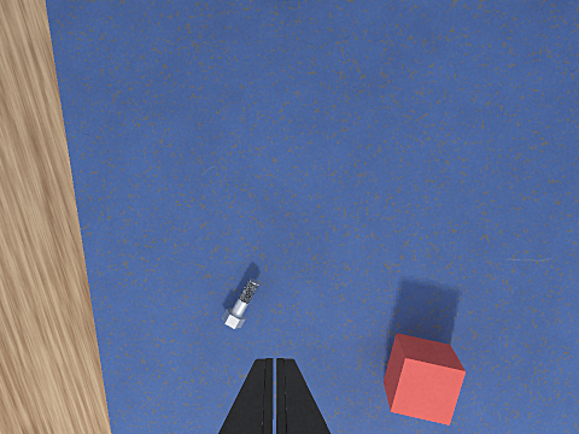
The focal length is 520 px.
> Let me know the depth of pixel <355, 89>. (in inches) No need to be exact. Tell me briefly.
9 inches.
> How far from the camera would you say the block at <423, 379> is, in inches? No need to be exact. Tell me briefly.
Looks like 9 inches.
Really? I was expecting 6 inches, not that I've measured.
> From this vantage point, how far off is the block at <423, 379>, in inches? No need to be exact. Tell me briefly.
9 inches, roughly.
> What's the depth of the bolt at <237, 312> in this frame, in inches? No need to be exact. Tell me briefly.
10 inches from the camera.
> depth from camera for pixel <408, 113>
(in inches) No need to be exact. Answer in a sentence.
It's 9 inches away.
